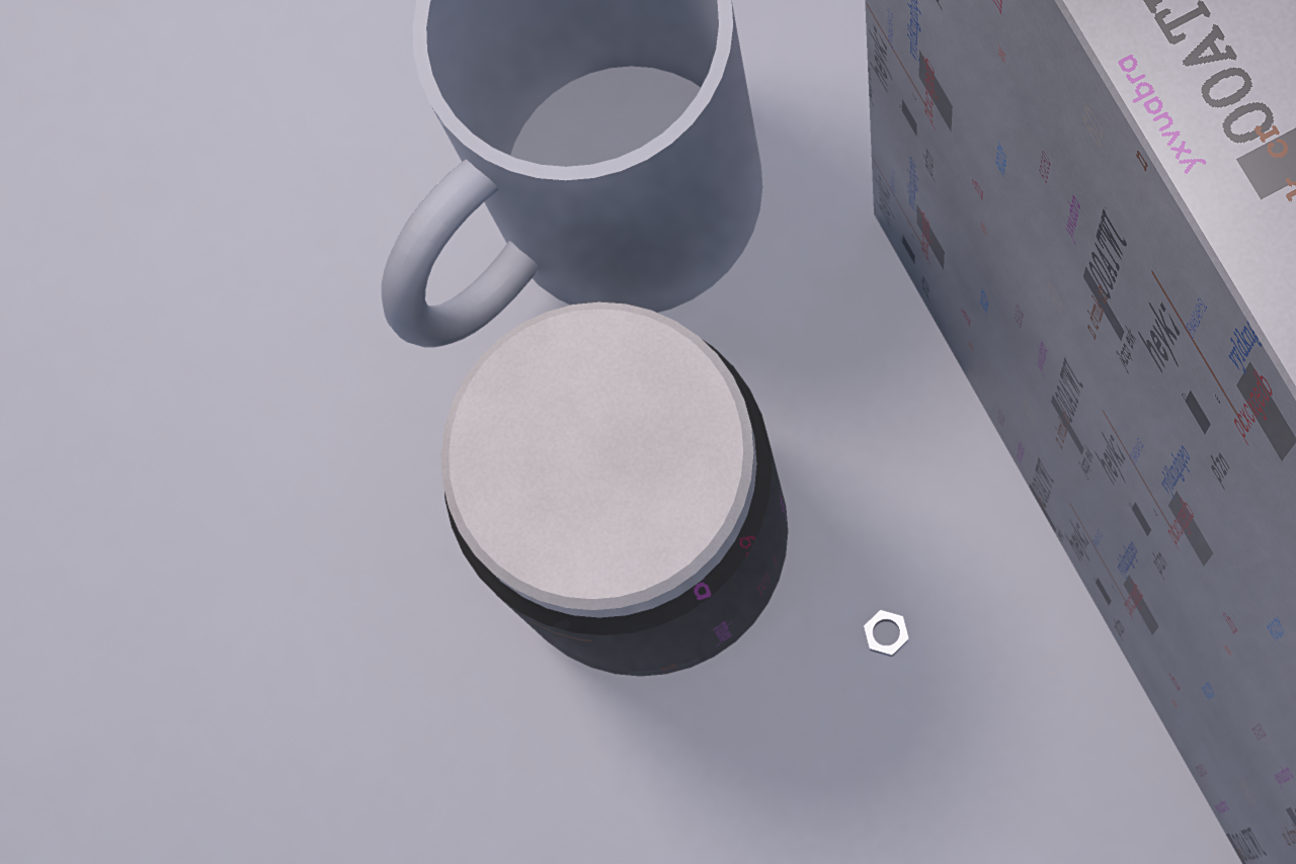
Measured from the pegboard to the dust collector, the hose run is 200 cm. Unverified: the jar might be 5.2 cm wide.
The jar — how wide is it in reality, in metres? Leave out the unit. 0.071
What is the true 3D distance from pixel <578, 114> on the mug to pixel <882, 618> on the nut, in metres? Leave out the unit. 0.152
